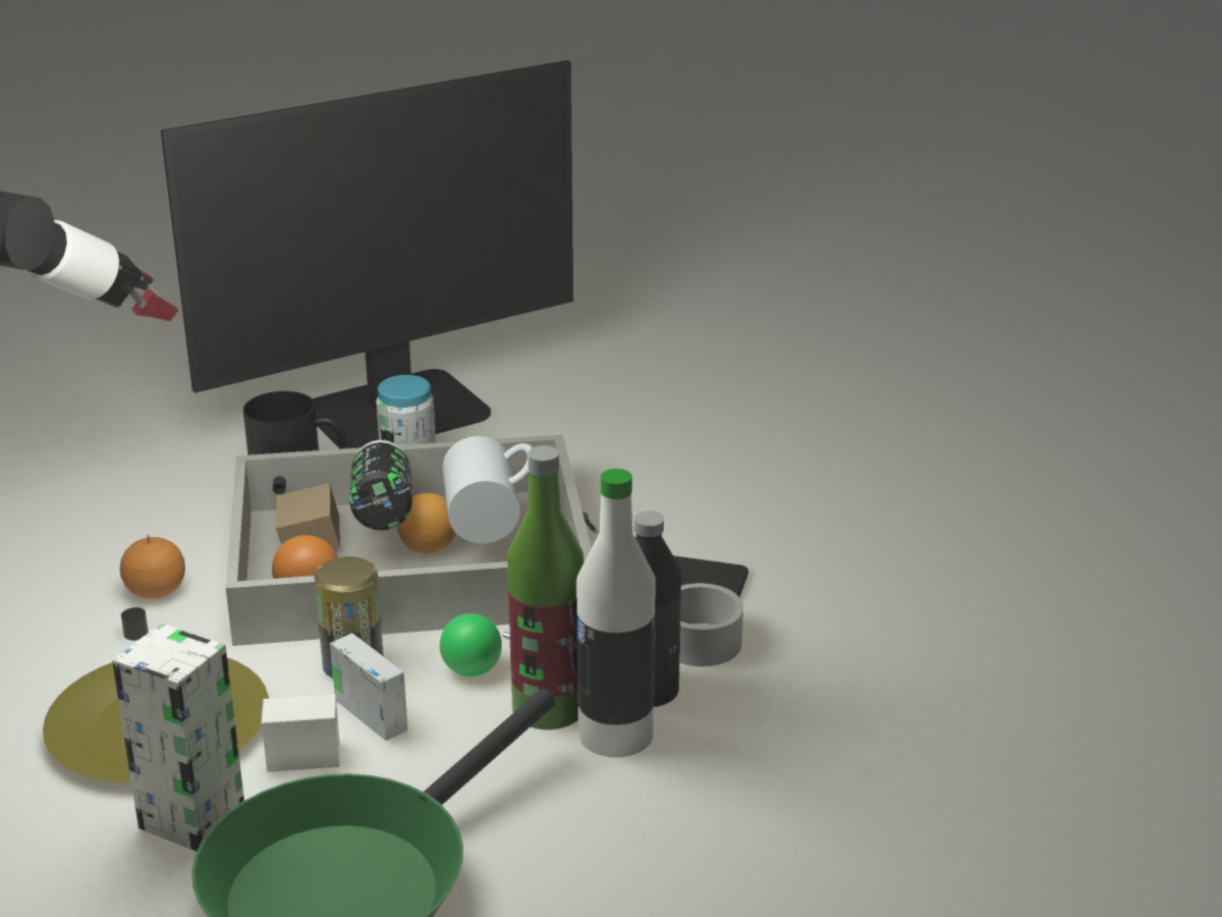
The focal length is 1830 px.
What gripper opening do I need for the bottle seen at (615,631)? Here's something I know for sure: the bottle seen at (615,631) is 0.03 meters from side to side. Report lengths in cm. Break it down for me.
Real span ≈ 3.0 cm (given)
Answer: 3.0 cm
